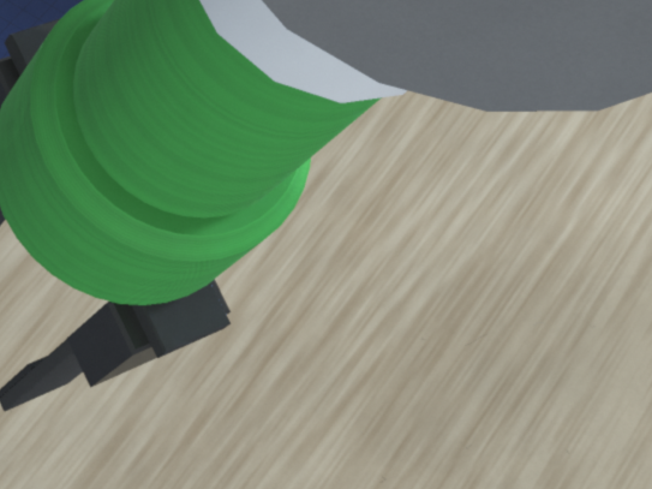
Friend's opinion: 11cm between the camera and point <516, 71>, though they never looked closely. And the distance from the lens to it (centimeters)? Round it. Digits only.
24

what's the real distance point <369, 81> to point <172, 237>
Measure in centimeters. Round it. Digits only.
8

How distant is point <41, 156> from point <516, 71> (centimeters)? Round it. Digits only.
14

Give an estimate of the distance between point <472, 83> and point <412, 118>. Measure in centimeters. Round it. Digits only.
73

